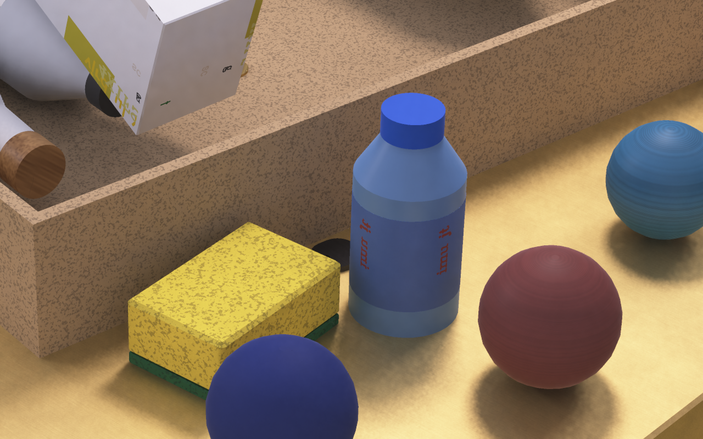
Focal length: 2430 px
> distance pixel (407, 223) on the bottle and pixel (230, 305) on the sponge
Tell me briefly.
Somewhere around 91 mm.
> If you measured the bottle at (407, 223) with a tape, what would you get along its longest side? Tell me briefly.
Maybe 119 mm.
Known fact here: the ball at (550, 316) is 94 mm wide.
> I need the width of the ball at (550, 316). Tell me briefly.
From what you told me, 94 mm.
